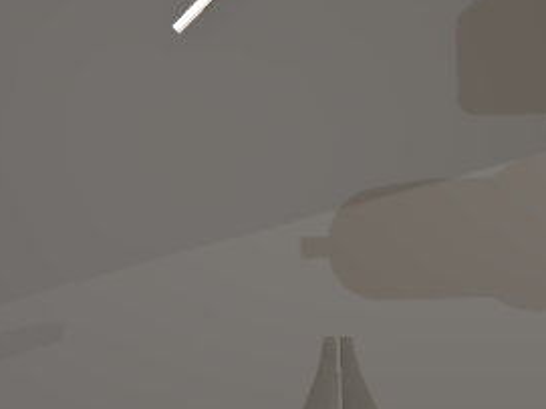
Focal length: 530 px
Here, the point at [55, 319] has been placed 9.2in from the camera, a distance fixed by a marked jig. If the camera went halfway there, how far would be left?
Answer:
It works out to 4.6in.
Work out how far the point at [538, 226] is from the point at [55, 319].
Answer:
The Euclidean distance from the point at [538, 226] to the point at [55, 319] measures 8.2in.
